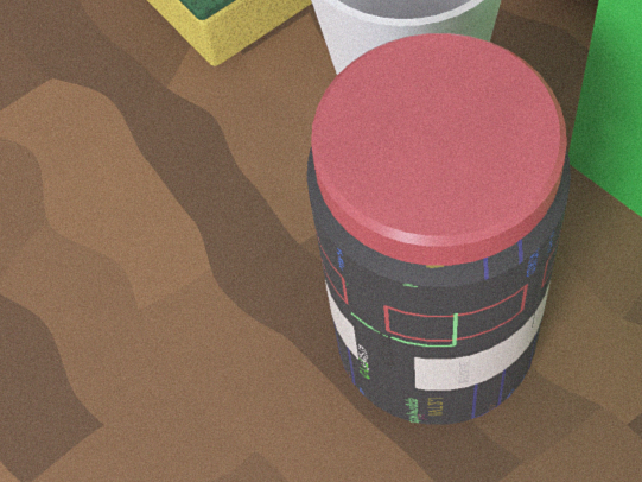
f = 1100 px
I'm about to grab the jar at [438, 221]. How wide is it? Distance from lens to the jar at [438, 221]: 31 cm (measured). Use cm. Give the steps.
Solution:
Depth = 31.0 cm (your figure)
Opposite edges: (312, 211), (557, 245)
Apparent size = √((557 − 312)² + (245 − 211)²) = 247 px
Physical size = depth × apparent size ÷ focal length = 31.0 × 247 ÷ 1100 = 7.0 cm
